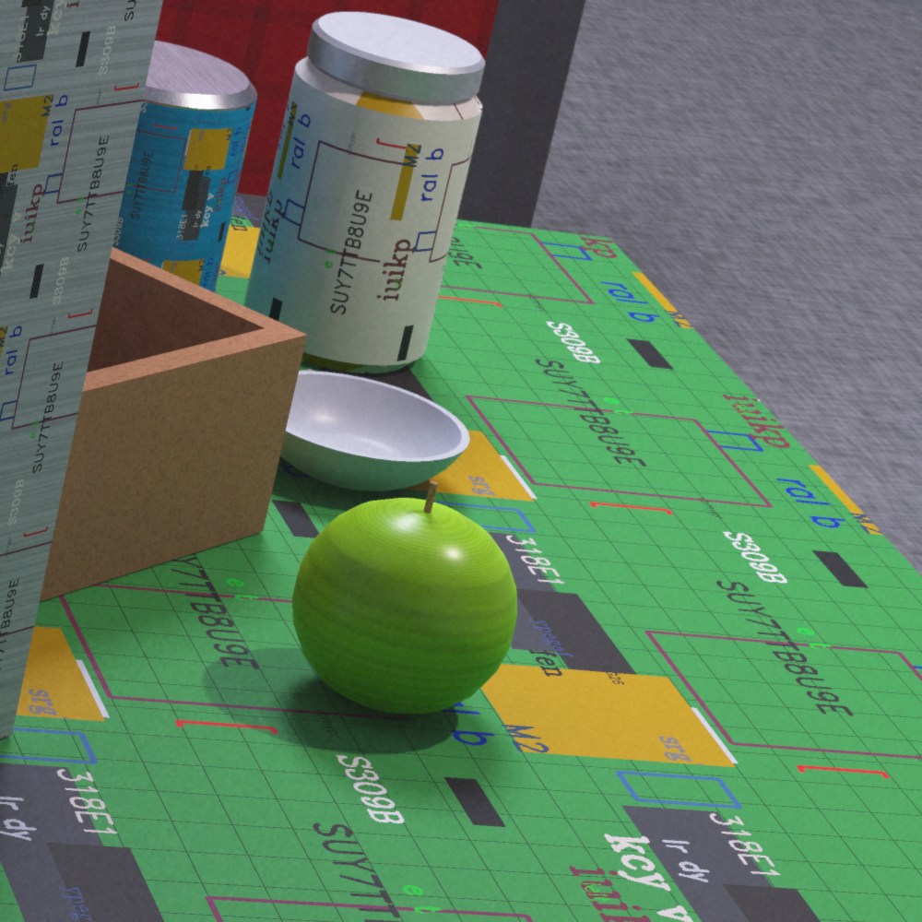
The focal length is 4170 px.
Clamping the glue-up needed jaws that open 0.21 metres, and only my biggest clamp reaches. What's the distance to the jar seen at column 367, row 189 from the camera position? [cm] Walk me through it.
Physical span ≈ 14.2 cm
Opposite edges: (327, 368), (403, 19)
Apparent span = sqrt((403 - 327)^2 + (368 - 19)^2) = 357 px
Distance from the camera = focal length * physical span / apparent span = 4170 * 14.2 / 357 = 165.9 cm
